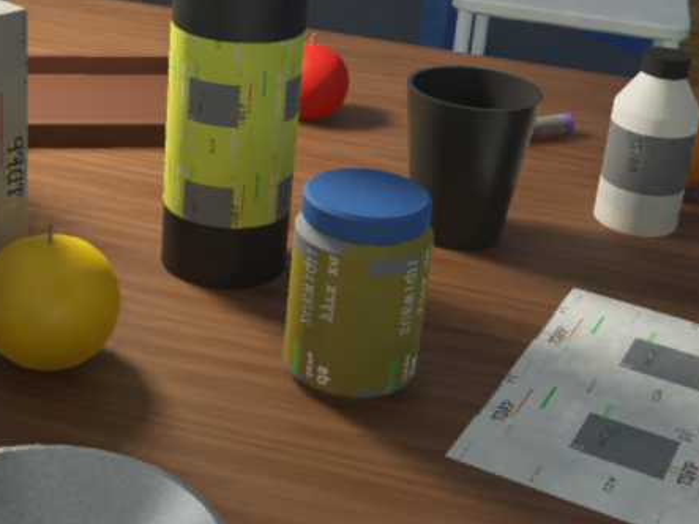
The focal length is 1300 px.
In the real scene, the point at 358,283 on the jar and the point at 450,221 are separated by 206 millimetres, point to point.
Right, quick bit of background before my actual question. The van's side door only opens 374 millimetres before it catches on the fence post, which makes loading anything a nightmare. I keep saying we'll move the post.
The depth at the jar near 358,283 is 632 millimetres.
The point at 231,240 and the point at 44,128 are 241 millimetres apart.
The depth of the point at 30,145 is 919 millimetres.
